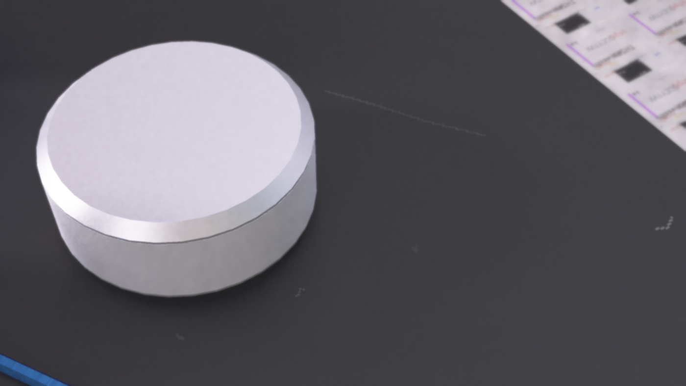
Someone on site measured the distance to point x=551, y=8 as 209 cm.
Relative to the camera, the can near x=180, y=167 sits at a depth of 31 cm.
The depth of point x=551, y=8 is 209 cm.
